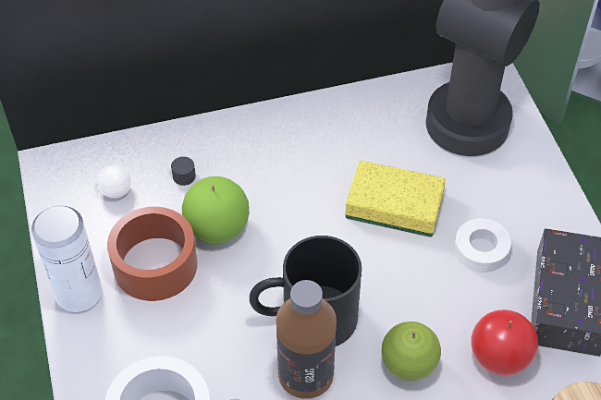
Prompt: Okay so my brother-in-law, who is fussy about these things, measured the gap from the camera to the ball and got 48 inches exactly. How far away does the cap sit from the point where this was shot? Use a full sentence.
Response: The depth of the cap is 49 inches.

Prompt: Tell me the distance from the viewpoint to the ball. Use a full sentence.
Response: The depth at the ball is 48 inches.

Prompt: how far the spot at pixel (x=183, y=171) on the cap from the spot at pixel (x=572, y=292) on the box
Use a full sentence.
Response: The segment joining the spot at pixel (x=183, y=171) on the cap and the spot at pixel (x=572, y=292) on the box has a length of 18 inches.

